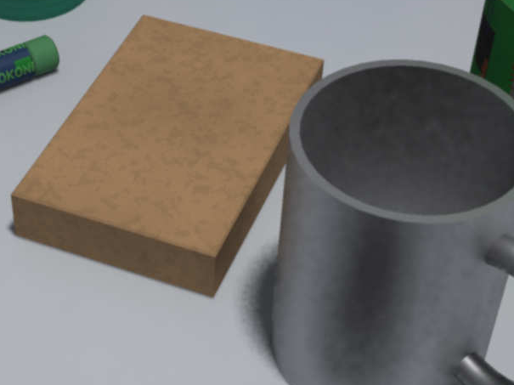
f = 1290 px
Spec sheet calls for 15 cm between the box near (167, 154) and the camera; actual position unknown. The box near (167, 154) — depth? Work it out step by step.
Actual size: about 8.0 cm
Opposite edges: (75, 107), (270, 190)
Apparent size = sqrt((270 - 75)^2 + (190 - 107)^2) = 212 px
Depth = focal length * actual size / apparent size = 1290 * 8.0 / 212 = 48.7 cm
